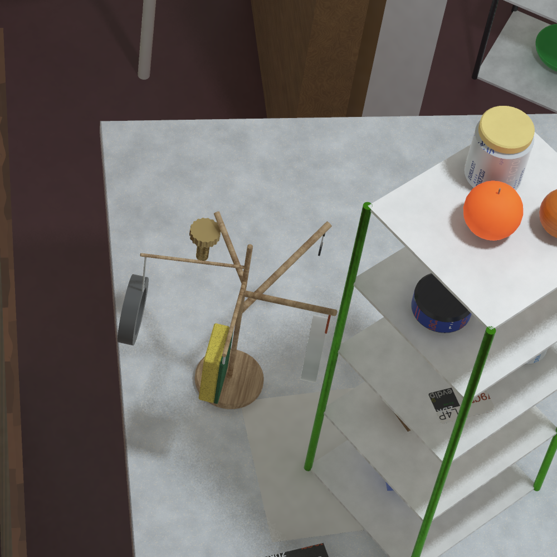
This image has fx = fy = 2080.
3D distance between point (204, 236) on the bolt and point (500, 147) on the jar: 0.63 m.
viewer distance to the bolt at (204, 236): 3.2 m.
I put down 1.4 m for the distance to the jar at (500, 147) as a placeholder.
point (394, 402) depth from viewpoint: 3 m.
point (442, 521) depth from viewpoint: 3.29 m.
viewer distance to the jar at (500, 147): 2.72 m.
